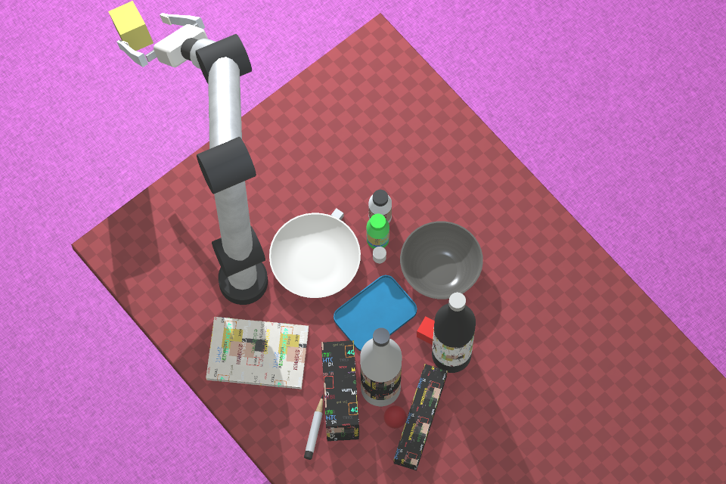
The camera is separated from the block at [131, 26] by 4 m.
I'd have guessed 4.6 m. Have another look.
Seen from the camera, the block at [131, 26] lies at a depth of 4 m.
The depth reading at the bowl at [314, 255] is 4.2 m.
